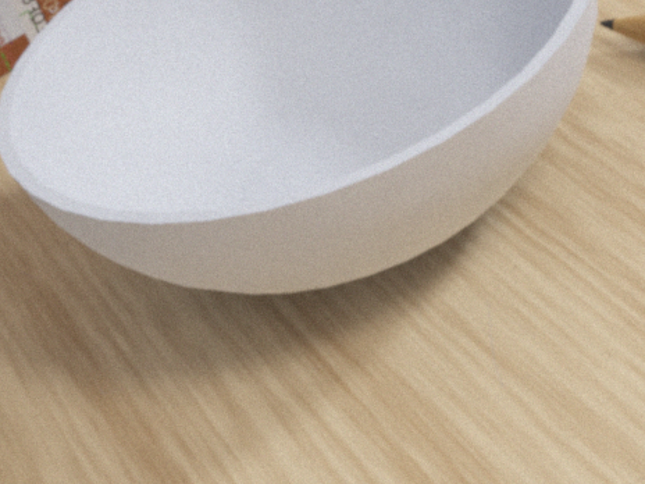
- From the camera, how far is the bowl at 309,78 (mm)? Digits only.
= 384
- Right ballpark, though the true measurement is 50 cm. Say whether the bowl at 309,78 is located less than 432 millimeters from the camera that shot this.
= no
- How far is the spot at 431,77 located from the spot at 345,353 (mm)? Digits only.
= 111
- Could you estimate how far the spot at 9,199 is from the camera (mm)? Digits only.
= 519
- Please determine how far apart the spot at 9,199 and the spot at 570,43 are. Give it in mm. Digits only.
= 210
